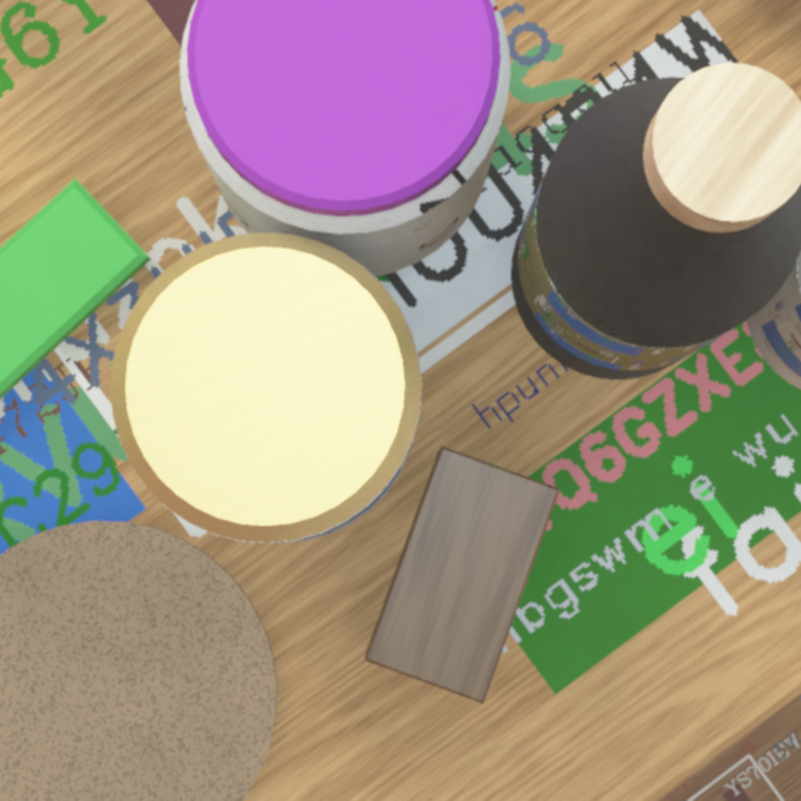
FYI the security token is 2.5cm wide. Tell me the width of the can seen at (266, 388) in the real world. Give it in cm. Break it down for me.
Distance from the camera ≈ 57.9 cm
Edge pixels: (111, 387), (420, 387)
Size in pixels = 420 − 111 = 309 px
Focal length ≈ 2450 px
Actual size = distance from the camera × size in pixels / focal length = 57.9 × 309 / 2450 = 7.3 cm
